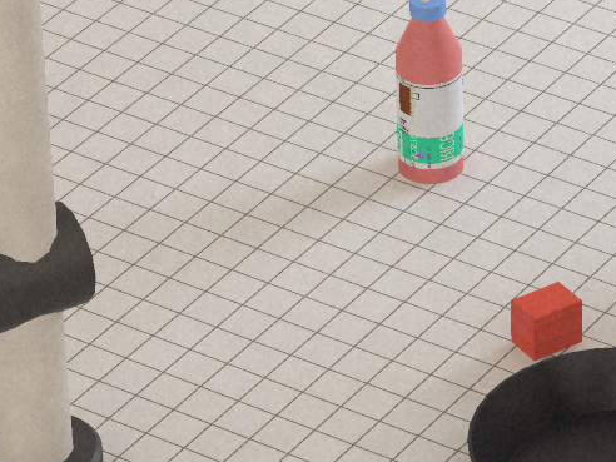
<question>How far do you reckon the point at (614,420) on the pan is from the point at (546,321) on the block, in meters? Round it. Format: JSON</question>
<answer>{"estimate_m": 0.1}</answer>
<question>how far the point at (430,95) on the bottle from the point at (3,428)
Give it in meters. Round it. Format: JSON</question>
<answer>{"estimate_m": 0.5}</answer>
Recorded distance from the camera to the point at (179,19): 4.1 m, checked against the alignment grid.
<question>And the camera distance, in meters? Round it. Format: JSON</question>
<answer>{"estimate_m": 4.1}</answer>
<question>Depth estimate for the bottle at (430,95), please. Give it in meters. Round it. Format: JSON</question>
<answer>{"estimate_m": 3.8}</answer>
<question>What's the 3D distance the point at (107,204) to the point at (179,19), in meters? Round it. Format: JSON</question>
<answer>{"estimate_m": 0.3}</answer>
